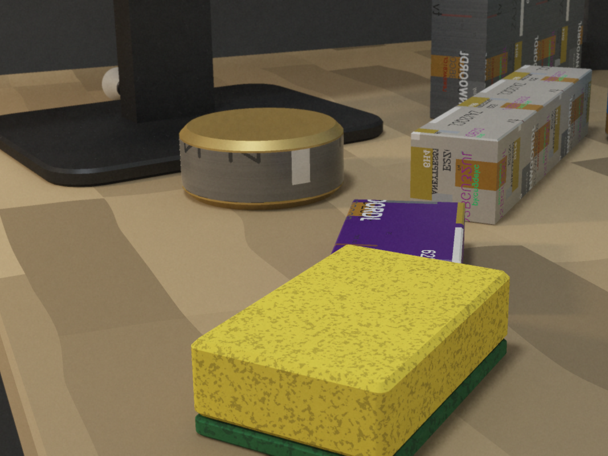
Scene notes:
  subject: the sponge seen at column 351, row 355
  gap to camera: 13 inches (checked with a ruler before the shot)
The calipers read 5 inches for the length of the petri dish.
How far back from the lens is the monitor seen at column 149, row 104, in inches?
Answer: Approximately 30 inches
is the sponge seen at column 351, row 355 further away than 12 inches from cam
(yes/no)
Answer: Yes
